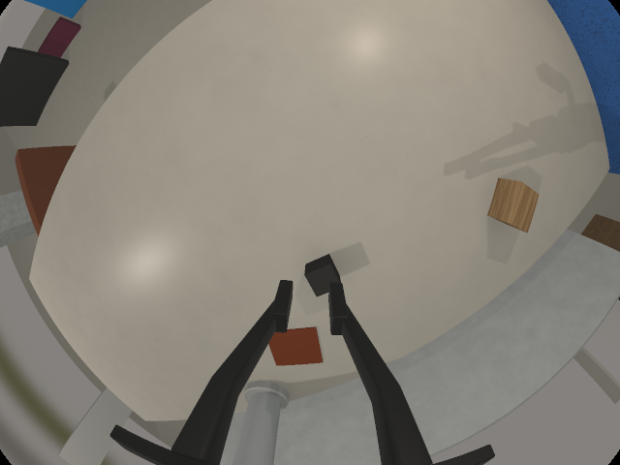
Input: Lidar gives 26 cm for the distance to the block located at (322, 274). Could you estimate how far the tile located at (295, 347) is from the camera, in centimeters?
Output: 32.9
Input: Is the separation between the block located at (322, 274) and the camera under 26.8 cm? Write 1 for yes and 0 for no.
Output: 1
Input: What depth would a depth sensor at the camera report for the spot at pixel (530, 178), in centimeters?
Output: 24.7
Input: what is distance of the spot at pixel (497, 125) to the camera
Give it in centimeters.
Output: 23.1
